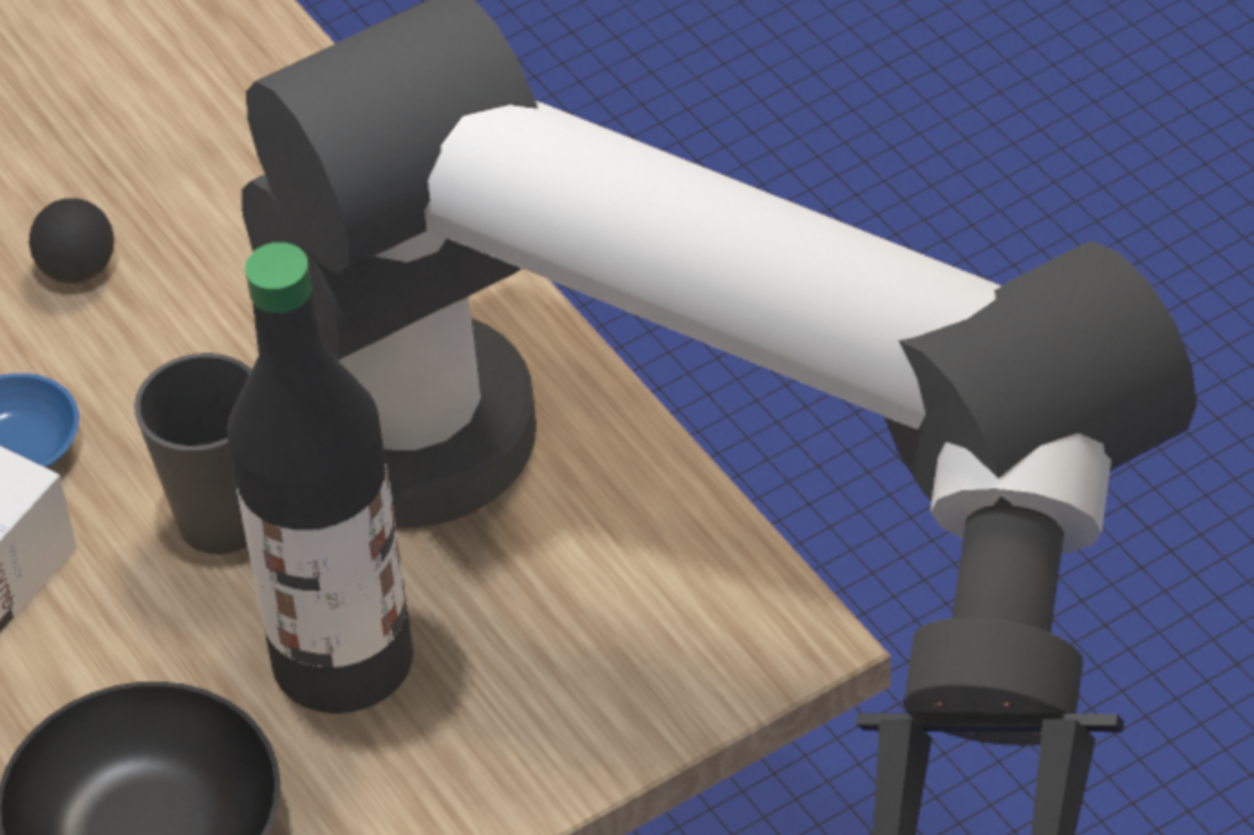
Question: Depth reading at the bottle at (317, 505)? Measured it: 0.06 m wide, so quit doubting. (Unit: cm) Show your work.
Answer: Actual span = 6.0 cm (as stated)
Opposite edges: (237, 489), (385, 466)
Span in pixels = √((385 - 237)² + (489 - 466)²) = 150 px
Focal length ≈ 3960 px
Depth = focal length · actual span / span in pixels = 3960 · 6.0 / 150 = 158.4 cm
